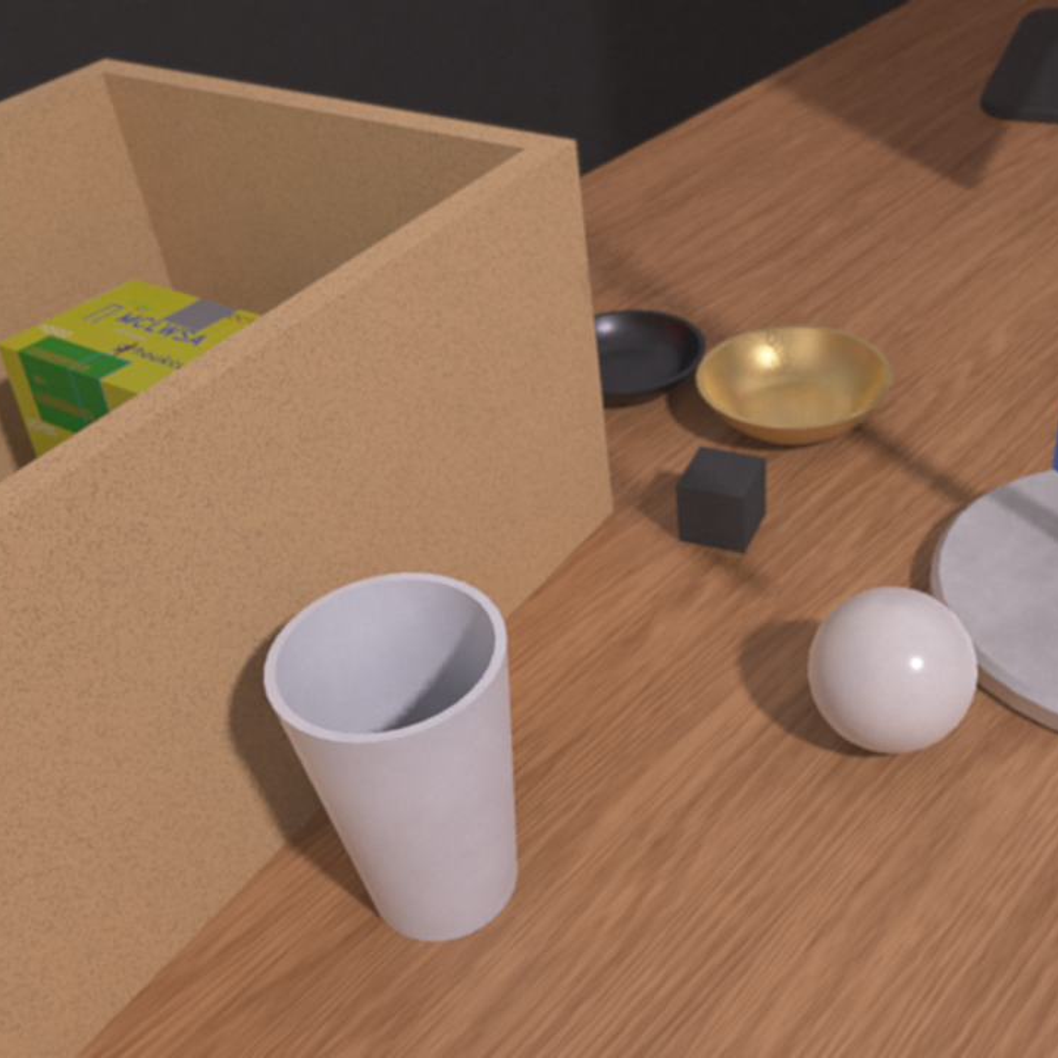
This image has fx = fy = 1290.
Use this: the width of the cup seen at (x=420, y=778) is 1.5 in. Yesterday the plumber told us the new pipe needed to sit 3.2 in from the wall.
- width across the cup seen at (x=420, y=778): 1.5 in
